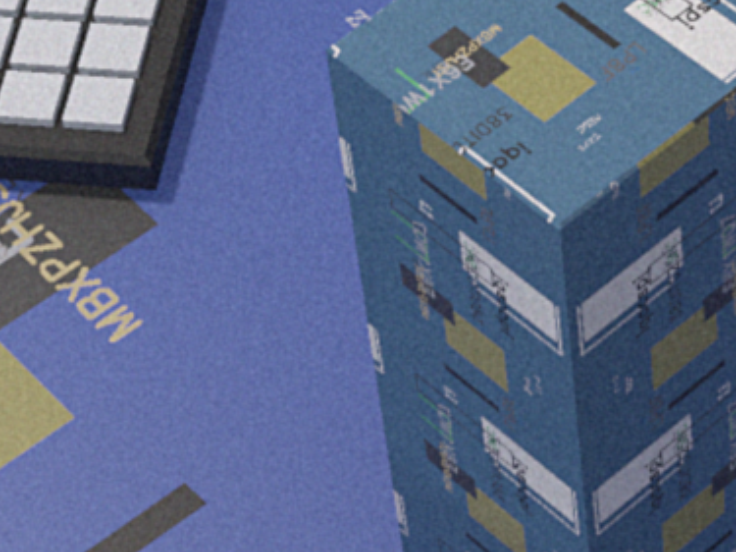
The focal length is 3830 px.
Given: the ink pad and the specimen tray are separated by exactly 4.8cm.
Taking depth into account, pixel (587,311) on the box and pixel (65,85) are 29.8cm apart.
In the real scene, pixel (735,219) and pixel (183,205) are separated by 26.2cm, point to point.
